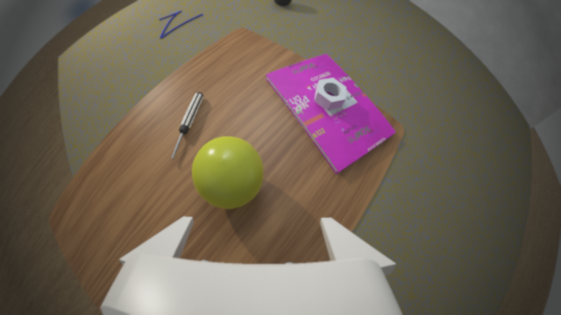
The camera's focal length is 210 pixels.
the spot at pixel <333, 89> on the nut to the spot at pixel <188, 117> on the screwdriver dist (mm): 198
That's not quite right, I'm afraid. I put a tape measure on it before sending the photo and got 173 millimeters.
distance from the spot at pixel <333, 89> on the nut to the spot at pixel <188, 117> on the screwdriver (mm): 173
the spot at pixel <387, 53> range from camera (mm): 317
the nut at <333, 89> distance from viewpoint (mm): 245
